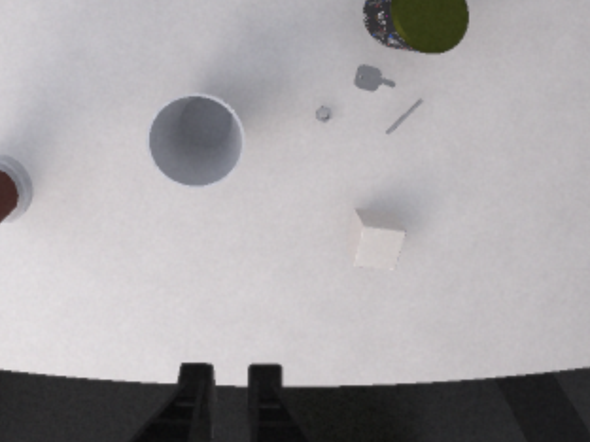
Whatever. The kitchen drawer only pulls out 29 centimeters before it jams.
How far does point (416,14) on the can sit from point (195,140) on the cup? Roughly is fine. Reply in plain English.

27 centimeters or so.

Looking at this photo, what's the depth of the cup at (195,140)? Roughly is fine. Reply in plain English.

Close to 47 centimeters.

